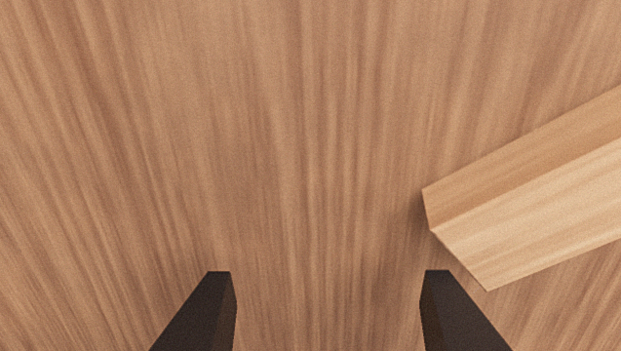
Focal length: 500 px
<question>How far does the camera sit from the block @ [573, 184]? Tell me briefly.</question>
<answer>0.098 metres, roughly.</answer>
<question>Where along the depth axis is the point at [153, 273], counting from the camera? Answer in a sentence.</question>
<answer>I'd estimate 0.145 metres.</answer>
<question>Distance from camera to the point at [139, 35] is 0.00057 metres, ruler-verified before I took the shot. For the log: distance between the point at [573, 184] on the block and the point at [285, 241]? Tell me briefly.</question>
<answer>About 0.071 metres.</answer>
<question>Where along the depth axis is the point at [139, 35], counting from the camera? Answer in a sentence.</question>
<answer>Roughly 0.099 metres. The 0.00057 metres figure must have the wrong number or unit.</answer>
